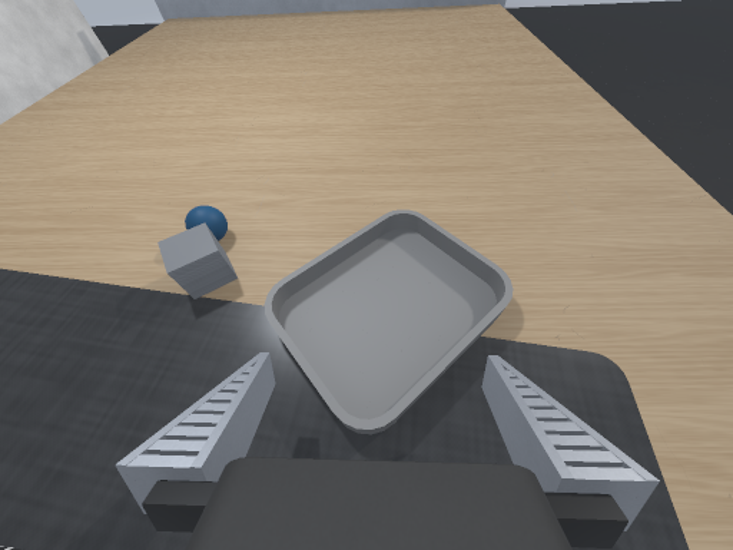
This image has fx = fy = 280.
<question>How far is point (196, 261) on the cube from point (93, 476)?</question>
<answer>Around 10.7 centimeters</answer>
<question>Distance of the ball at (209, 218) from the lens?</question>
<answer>Around 18.8 centimeters</answer>
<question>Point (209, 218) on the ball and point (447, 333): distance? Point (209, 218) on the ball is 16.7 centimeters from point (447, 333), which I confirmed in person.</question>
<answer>16.7 centimeters</answer>
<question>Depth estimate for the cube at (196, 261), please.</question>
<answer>Around 15.5 centimeters</answer>
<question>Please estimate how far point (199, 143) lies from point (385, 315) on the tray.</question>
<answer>Around 27.2 centimeters</answer>
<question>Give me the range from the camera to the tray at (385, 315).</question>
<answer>Around 15.8 centimeters</answer>
